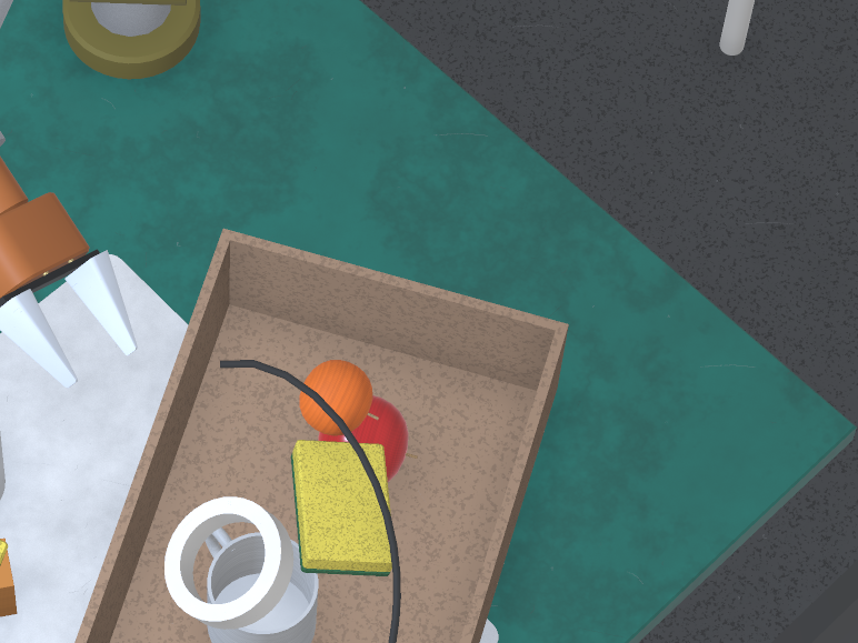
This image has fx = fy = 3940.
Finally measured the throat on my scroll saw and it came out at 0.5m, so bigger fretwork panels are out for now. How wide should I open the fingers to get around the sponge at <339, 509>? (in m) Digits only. 0.07
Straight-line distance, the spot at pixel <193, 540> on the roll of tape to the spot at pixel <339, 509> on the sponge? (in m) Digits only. 0.12
